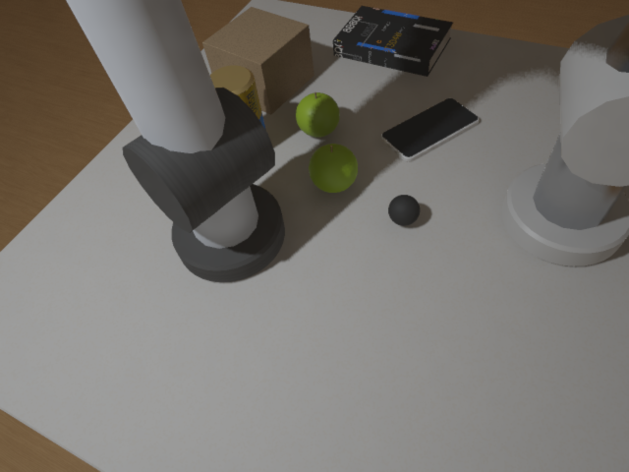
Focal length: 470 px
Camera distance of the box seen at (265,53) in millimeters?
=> 697 millimetres
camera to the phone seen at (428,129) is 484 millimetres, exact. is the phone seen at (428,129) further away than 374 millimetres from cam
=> Yes
